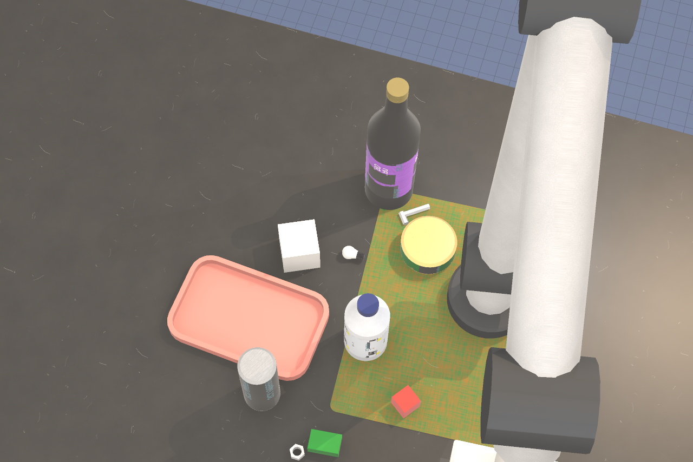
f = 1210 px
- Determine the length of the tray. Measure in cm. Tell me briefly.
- It's about 22 cm long.
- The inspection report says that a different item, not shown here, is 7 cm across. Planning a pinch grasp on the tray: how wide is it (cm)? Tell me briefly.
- I'd say 14 cm.
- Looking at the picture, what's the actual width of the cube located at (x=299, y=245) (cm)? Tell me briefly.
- 6 cm wide.
